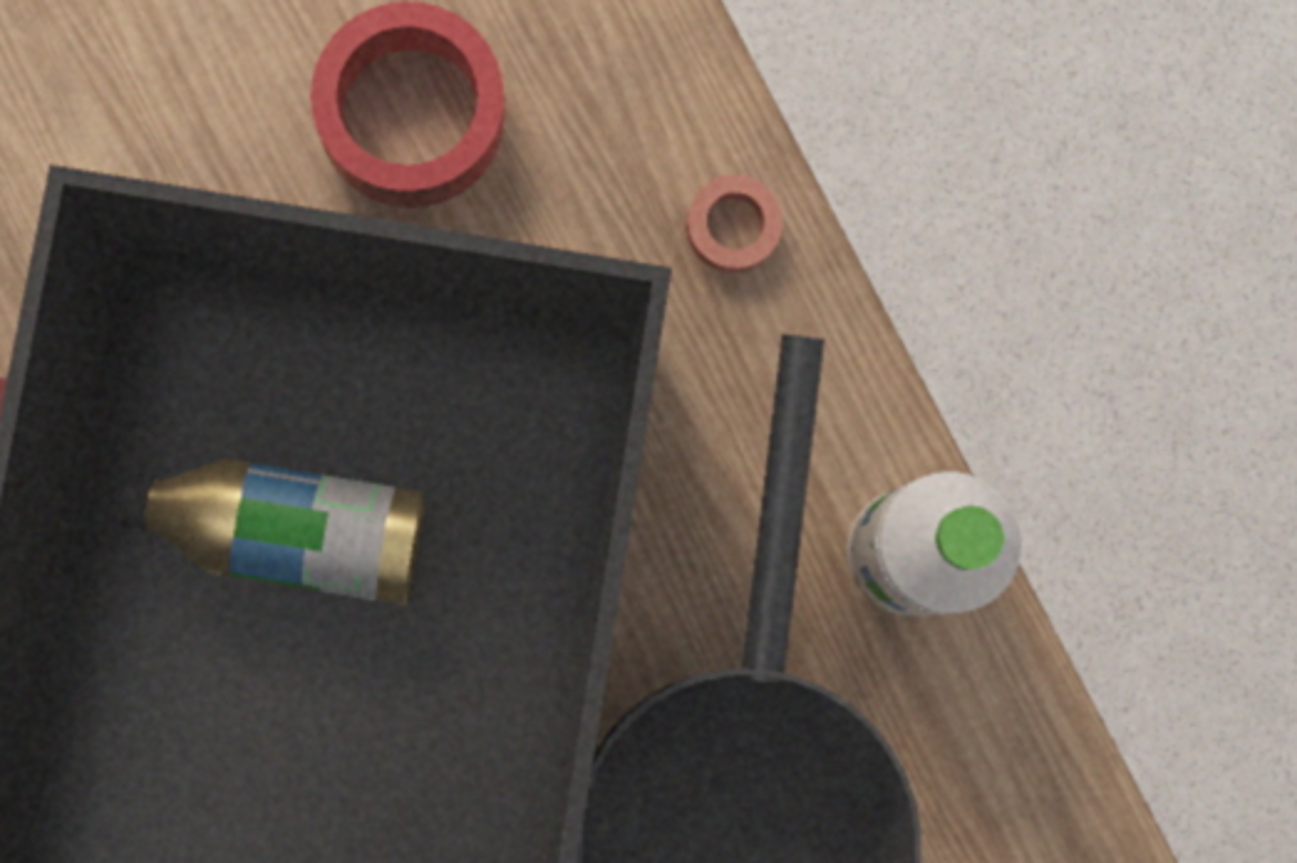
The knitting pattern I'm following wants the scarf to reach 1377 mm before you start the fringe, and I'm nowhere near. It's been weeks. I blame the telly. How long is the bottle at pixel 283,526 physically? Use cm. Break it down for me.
Distance from the camera: about 113.4 cm
Opposite edges: (122, 499), (415, 548)
Size in pixels = sqrt((415 - 122)^2 + (548 - 499)^2) = 297 px
Focal length: about 2190 px
Real size = distance from the camera * size in pixels / focal length = 113.4 * 297 / 2190 = 15.4 cm
